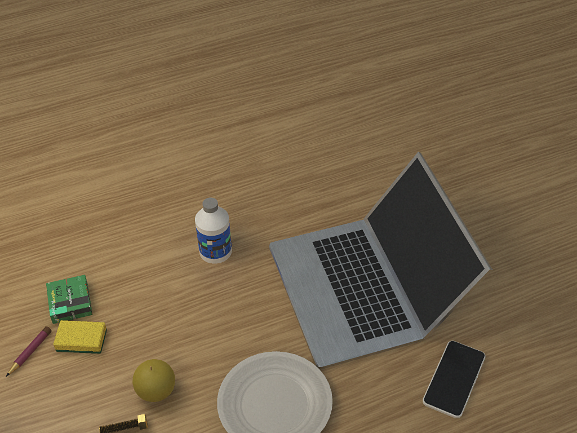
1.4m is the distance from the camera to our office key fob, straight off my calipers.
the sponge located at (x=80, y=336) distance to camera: 1.62m
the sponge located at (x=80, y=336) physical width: 0.06m
